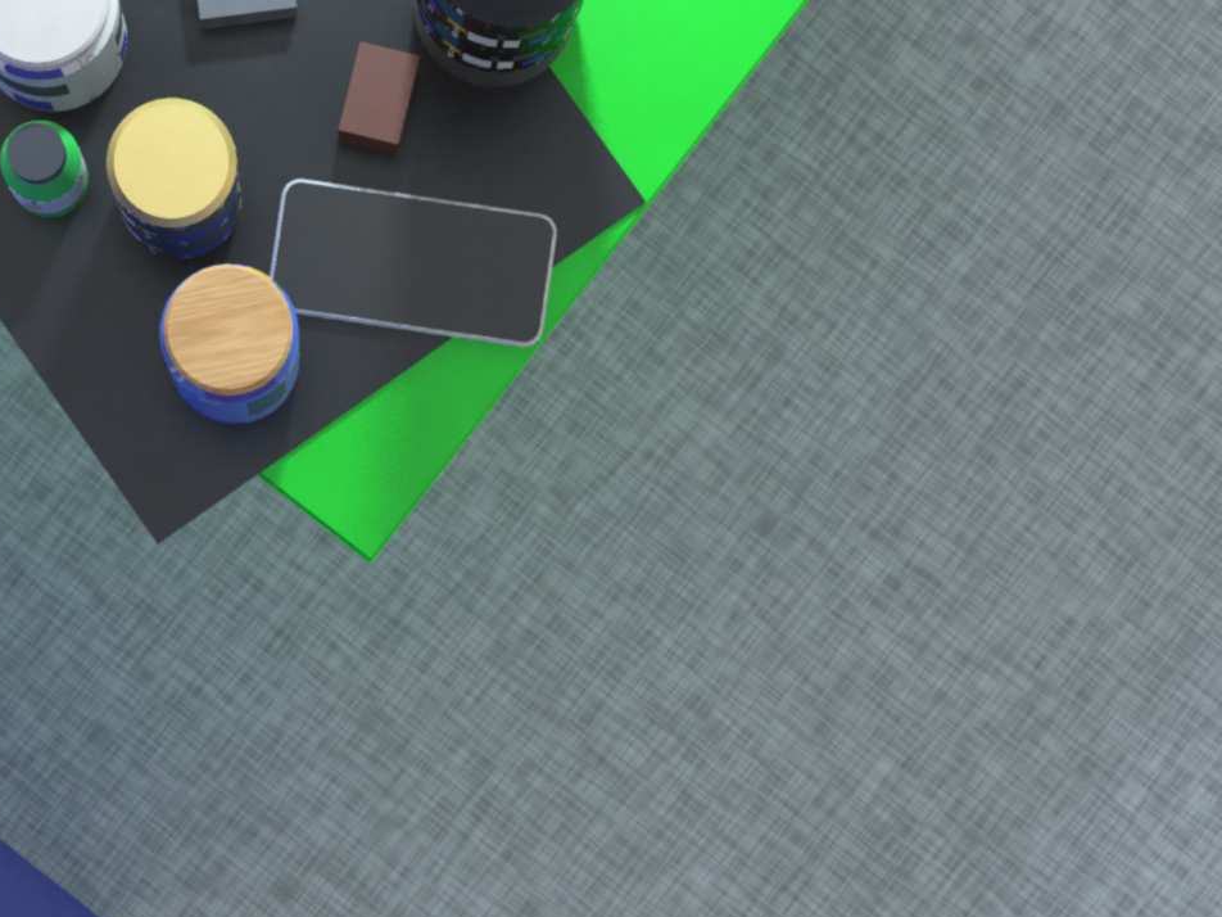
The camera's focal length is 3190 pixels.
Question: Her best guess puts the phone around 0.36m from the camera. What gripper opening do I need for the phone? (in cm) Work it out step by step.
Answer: Distance from the camera ≈ 172.1 cm
Endpoints: (402, 329), (421, 197)
Size in pixels = √((421 - 402)² + (329 - 197)²) = 133 px
Actual size = distance from the camera × size in pixels / focal length = 172.1 × 133 / 3190 = 7.2 cm
